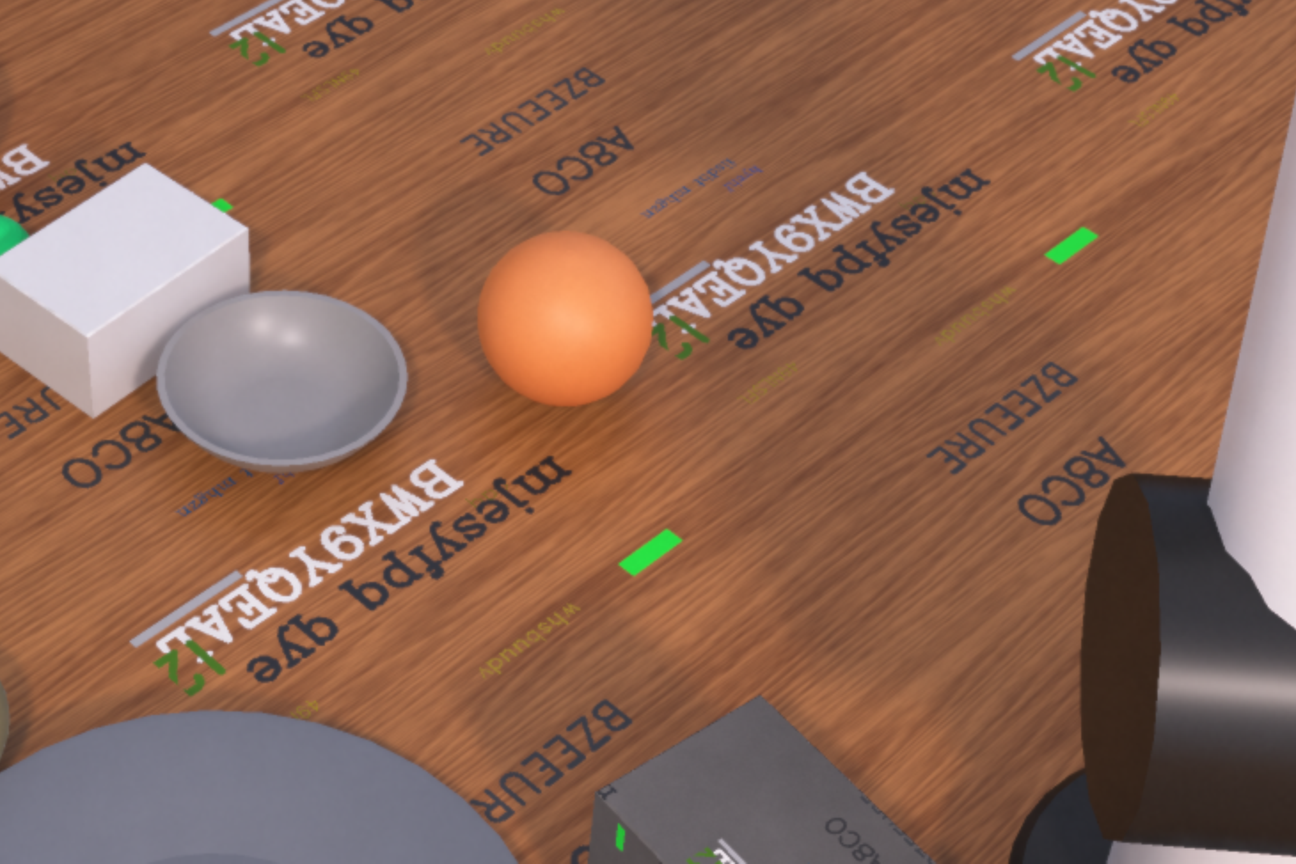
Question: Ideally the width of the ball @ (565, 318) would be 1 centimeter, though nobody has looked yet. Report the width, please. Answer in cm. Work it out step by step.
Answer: Depth ≈ 105.5 cm
Endpoints: (503, 380), (626, 257)
Apparent size = √((626 − 503)² + (380 − 257)²) = 174 px
Focal length ≈ 2820 px
Real size = depth × apparent size / focal length = 105.5 × 174 / 2820 = 6.5 cm
